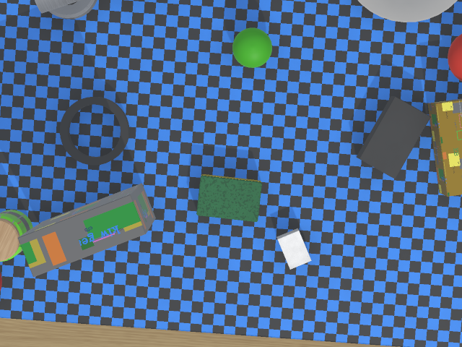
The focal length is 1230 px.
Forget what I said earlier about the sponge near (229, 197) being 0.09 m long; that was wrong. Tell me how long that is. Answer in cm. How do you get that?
Distance ~ 175.2 cm
Opposite edges: (198, 194), (259, 201)
Size in the image = sqrt((259 - 198)**2 + (201 - 194)**2) = 61 px
True size = distance * size in the image / focal length = 175.2 * 61 / 1230 = 8.7 cm
